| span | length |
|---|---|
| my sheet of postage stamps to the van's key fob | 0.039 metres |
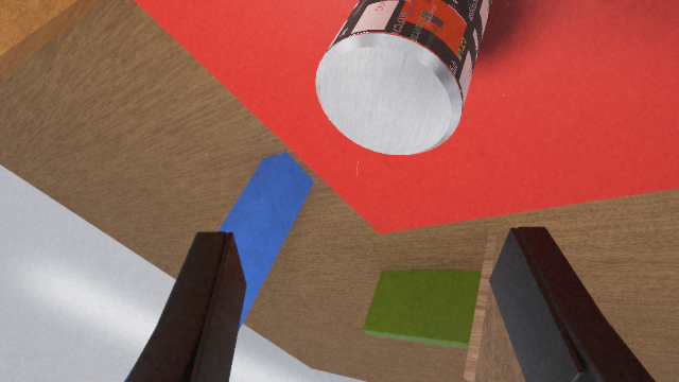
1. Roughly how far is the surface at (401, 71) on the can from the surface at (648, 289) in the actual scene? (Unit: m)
2.026 metres
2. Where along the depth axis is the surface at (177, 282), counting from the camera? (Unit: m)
0.093 metres
